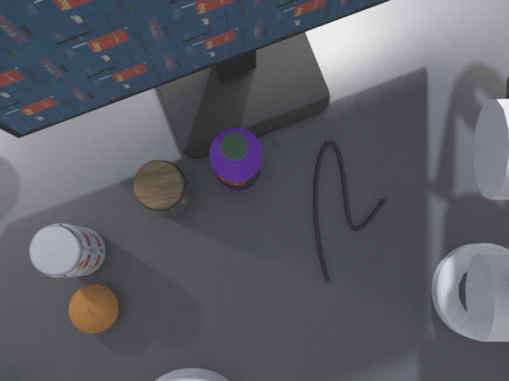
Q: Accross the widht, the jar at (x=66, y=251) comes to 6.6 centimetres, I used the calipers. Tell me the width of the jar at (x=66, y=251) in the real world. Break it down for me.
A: Physical size ≈ 6.6 cm (your figure)
So the width is 6.6 cm.
